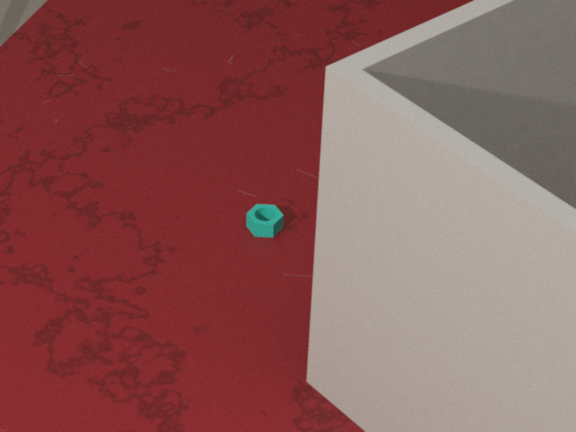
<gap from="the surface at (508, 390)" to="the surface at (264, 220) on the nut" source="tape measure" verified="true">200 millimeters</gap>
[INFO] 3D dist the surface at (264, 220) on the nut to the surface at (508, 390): 200 millimeters
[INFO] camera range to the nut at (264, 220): 687 millimeters
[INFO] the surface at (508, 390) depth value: 512 millimeters
